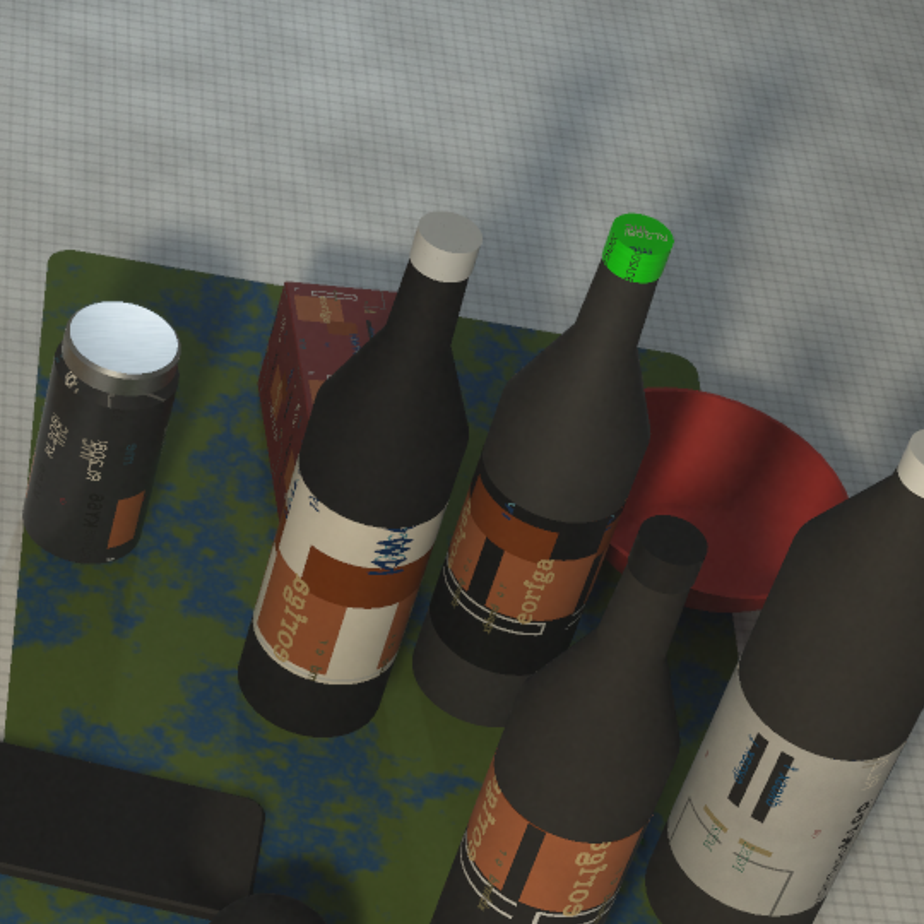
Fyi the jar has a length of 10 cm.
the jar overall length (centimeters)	10
